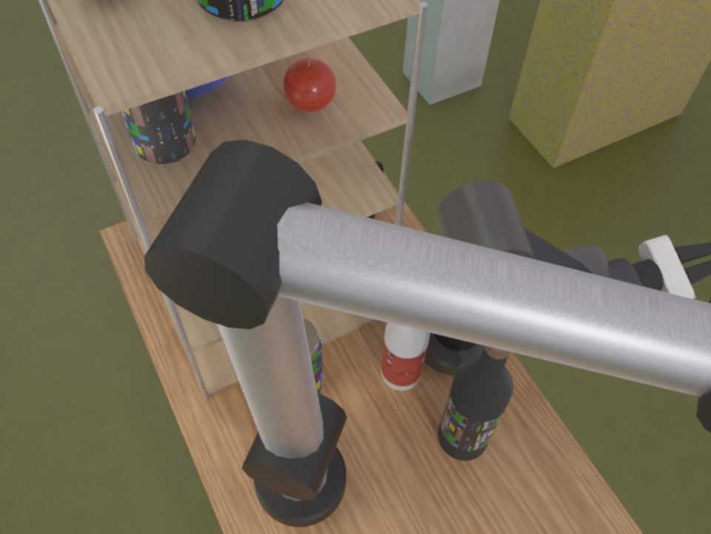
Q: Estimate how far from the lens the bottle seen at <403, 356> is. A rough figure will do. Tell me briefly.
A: The depth is 1.02 metres.
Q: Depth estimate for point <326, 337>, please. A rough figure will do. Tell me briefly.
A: Close to 1.15 metres.
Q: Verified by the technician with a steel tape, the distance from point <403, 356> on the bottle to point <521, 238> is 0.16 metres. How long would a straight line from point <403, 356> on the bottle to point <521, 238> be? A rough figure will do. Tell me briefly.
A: It comes to 0.16 metres.
